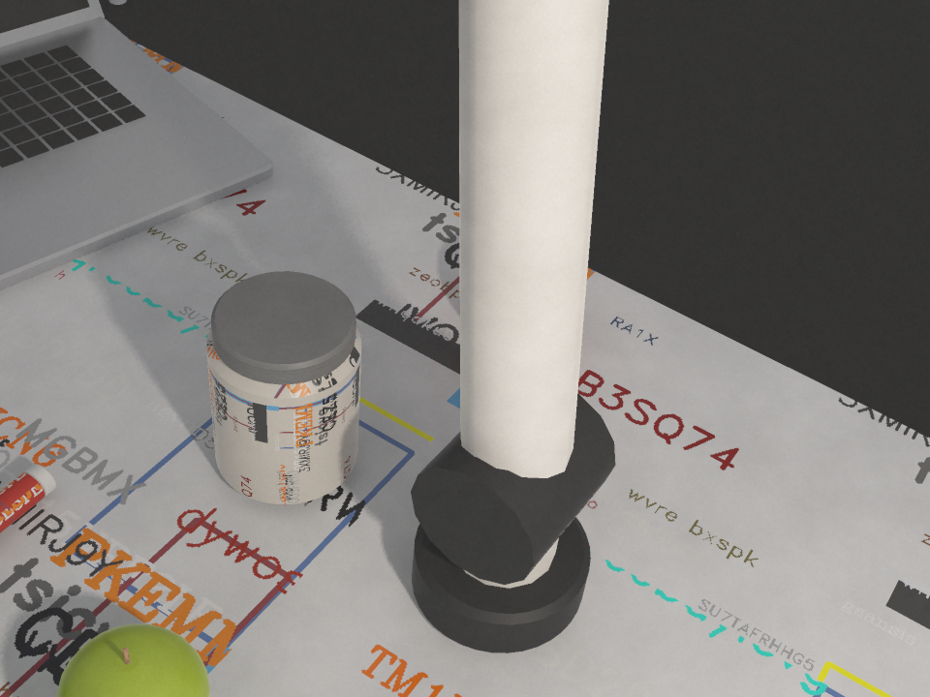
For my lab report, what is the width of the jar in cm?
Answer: 7.8 cm
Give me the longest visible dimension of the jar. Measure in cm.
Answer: 13.1 cm
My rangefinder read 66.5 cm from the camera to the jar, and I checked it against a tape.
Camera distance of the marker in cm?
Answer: 68.5 cm
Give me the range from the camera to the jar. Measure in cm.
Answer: 66.5 cm
